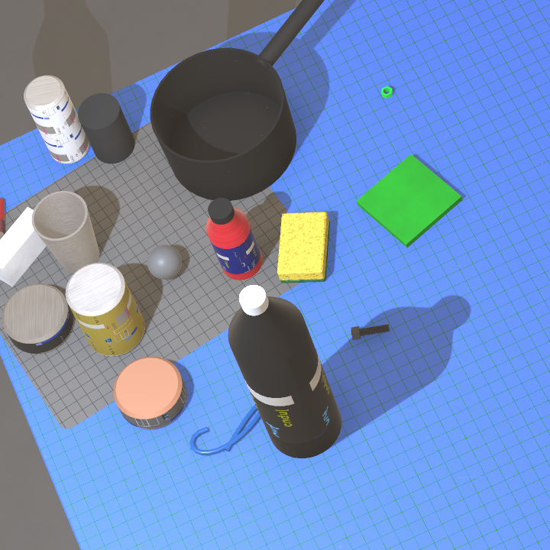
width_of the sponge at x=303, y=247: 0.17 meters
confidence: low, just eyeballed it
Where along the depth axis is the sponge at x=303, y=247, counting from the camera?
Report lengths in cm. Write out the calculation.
True size: about 5.9 cm
Opposite edges: (279, 245), (327, 249)
Size in the image = sqrt((327 - 279)^2 + (249 - 245)^2) = 48 px
Focal length: about 2750 px
Distance from the camera = focal length * true size / size in the image = 2750 * 5.9 / 48 = 338.0 cm
